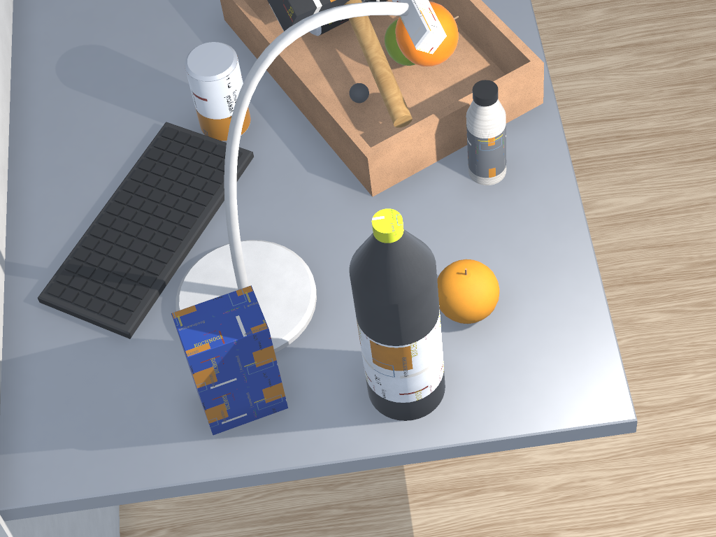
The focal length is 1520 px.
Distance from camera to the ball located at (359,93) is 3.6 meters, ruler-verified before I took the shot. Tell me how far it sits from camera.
3.6 meters
